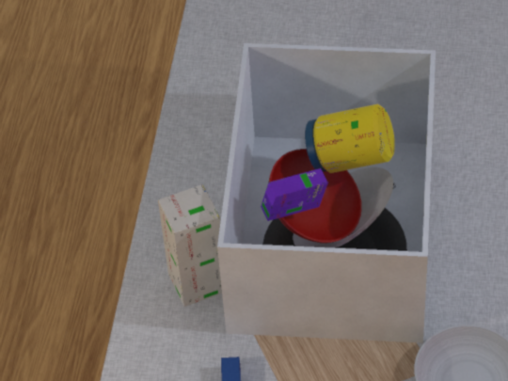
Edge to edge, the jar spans 0.09 meters.
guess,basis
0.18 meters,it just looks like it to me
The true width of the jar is 0.09 meters.
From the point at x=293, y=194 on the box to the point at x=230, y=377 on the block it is 0.29 meters.
